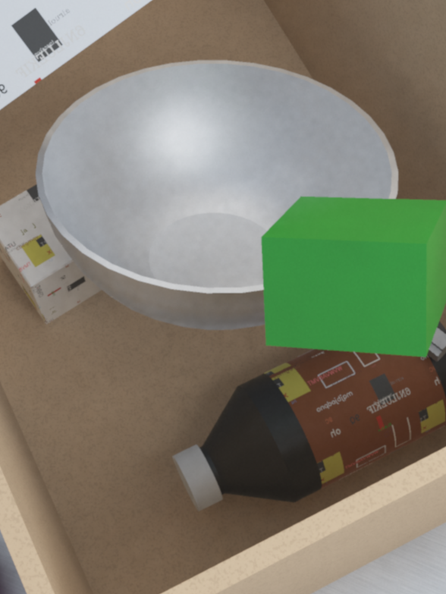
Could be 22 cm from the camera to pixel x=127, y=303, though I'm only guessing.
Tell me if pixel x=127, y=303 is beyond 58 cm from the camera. no
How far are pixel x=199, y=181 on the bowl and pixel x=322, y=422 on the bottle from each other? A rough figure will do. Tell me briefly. Around 14 cm.
